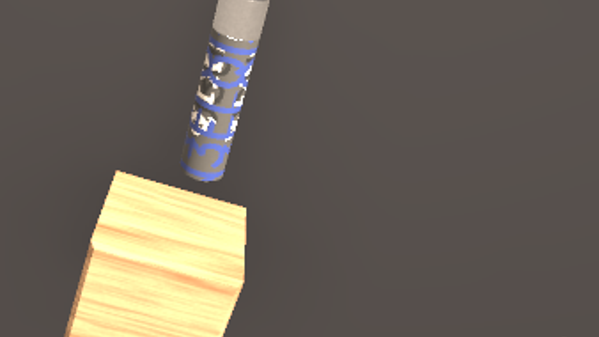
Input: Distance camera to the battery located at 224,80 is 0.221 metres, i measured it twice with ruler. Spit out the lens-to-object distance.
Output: 0.221 metres
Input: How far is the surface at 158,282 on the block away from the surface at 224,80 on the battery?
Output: approx. 0.063 metres
